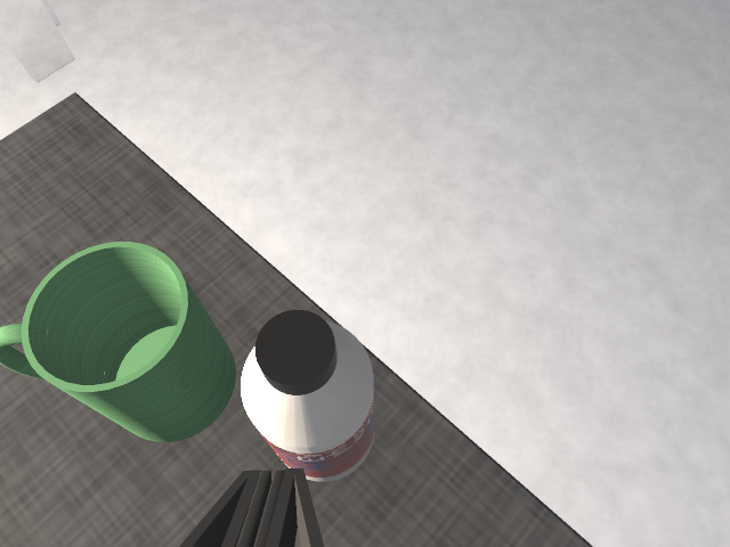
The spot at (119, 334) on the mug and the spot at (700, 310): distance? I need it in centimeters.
130.3 cm

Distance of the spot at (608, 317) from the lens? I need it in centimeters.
128.5 cm

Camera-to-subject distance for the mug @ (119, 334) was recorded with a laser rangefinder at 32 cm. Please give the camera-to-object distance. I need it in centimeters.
32 cm

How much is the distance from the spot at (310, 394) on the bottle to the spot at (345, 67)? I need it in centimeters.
149.6 cm

